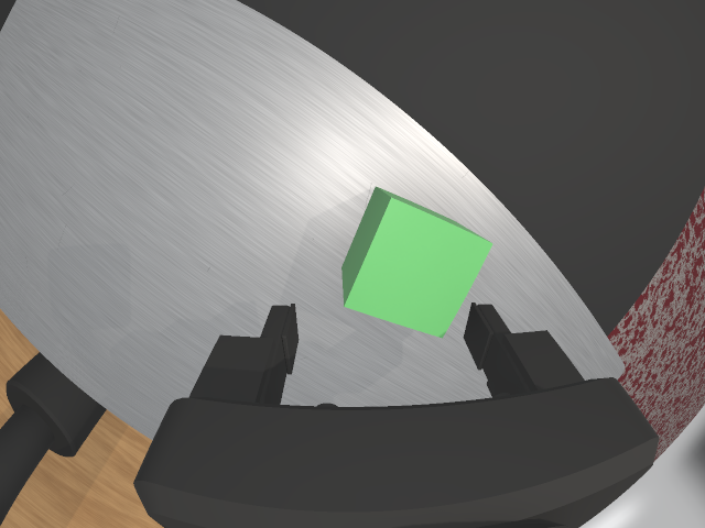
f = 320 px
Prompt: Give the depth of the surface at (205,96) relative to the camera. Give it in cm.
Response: 10.9

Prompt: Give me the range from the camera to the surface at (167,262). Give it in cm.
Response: 13.1

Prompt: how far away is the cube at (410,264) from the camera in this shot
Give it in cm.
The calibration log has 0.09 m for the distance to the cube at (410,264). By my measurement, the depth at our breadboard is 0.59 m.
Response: 9

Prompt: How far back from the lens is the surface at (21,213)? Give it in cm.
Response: 10.6

